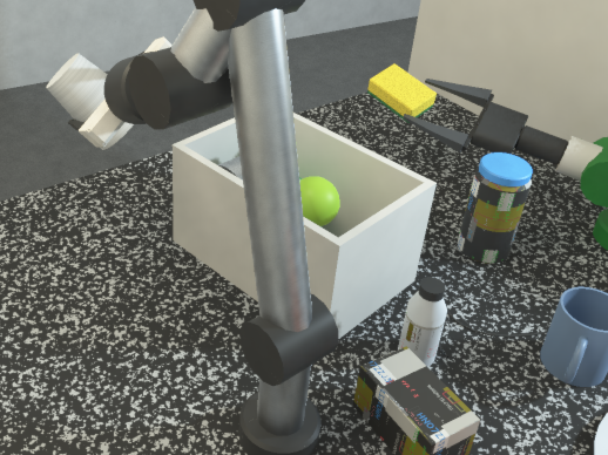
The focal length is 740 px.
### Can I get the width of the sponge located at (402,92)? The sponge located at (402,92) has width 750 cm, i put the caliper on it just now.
That 750 cm doesn't fit this picture. I'd estimate 7 cm.

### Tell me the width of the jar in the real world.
7 cm.

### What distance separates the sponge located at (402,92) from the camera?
119 cm.

